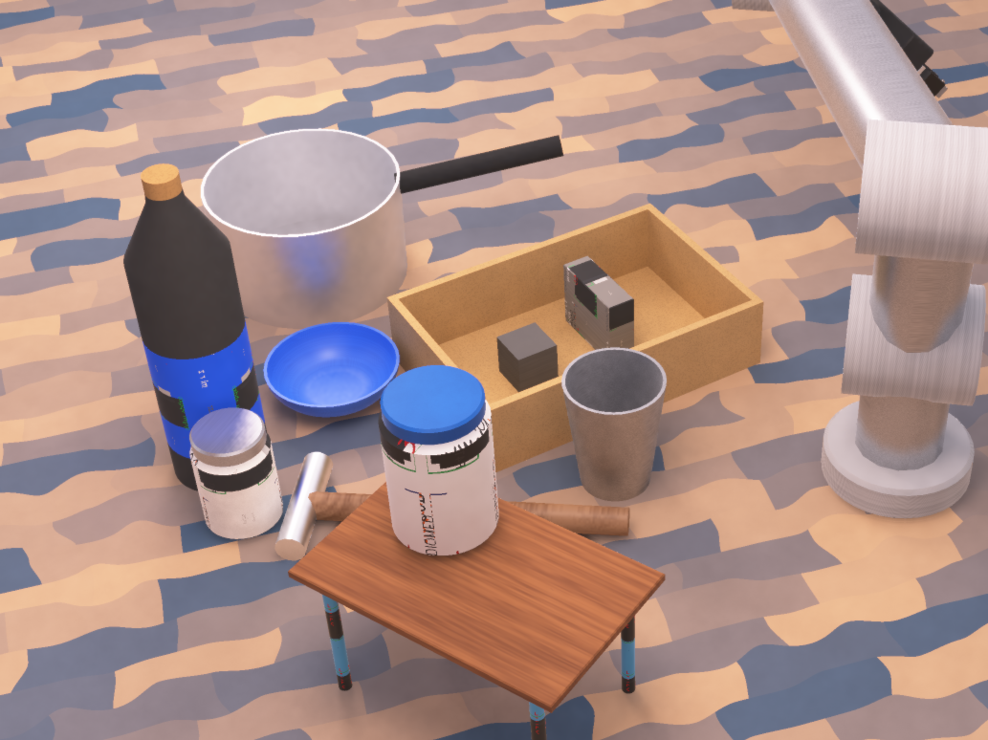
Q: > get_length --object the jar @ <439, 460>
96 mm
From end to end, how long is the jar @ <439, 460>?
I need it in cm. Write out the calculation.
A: Physical size ~ 9.6 cm (your figure)
No estimate is needed, so the answer is 9.6 cm.
